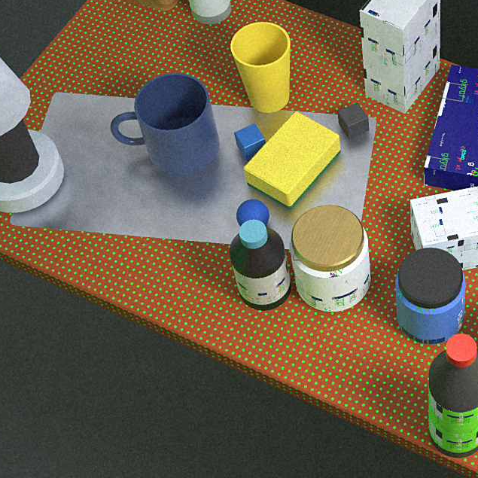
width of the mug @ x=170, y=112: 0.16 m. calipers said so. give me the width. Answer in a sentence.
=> I'll go with the given 0.16 m.
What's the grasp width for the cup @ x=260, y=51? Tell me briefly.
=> 0.09 m wide.
